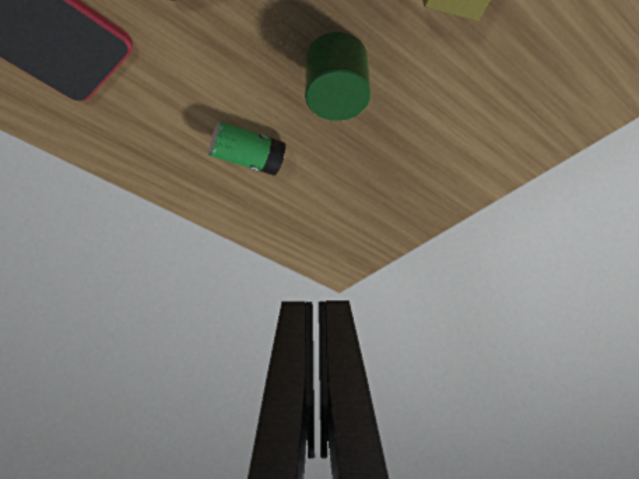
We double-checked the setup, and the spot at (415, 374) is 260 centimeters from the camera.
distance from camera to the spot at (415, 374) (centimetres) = 260
